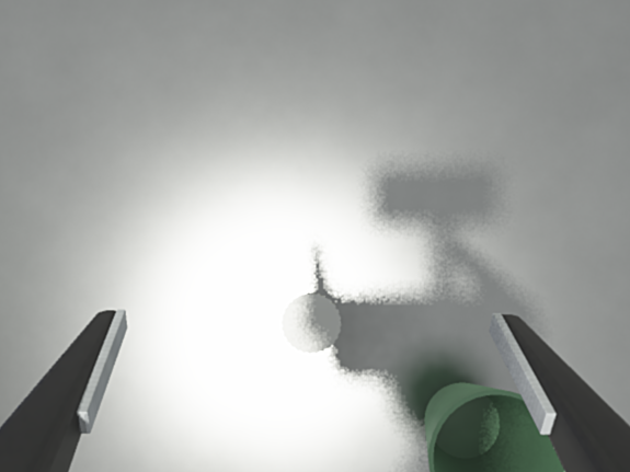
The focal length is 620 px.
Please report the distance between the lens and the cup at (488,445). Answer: 0.495 metres, roughly.
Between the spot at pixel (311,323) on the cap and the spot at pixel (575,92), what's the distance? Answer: 0.289 metres
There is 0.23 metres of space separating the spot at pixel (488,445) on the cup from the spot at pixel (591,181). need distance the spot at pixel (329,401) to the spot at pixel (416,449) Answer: 0.08 metres
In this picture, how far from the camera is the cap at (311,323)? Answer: That's 0.497 metres.
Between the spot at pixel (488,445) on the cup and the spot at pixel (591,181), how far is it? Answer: No need to estimate: it's 0.23 metres.
